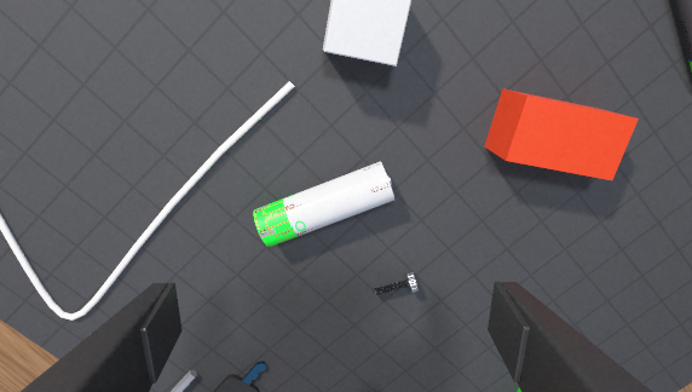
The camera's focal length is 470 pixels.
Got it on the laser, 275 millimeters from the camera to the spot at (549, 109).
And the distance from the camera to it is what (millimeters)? 275
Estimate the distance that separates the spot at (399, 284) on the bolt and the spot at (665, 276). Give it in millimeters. 204
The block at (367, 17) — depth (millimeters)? 249
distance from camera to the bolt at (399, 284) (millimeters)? 335
